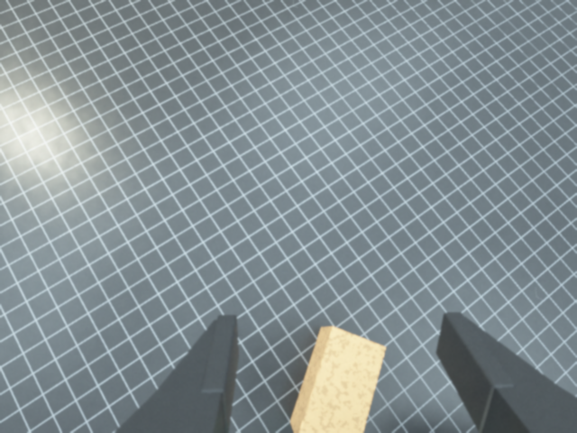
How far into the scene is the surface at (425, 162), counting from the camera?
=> approximately 13.1 inches
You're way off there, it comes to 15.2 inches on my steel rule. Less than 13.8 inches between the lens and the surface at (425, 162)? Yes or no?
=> no
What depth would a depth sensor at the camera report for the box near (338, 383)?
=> approximately 10.4 inches
